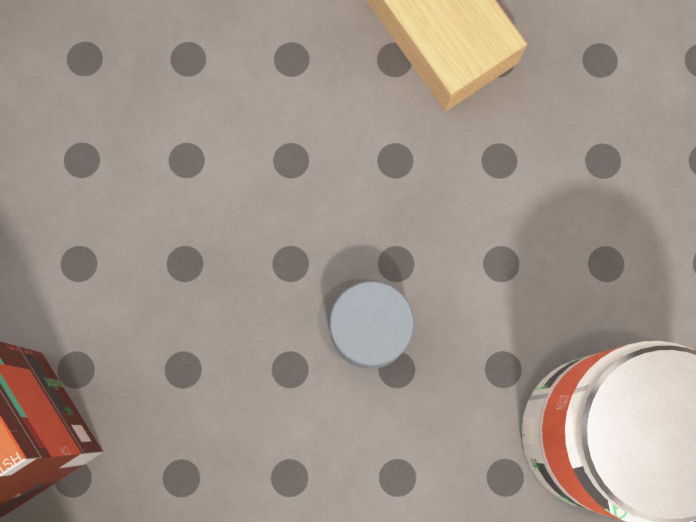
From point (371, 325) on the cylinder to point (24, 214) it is 19 cm.
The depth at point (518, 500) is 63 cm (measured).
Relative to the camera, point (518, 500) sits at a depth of 63 cm.
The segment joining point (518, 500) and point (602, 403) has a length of 15 cm.
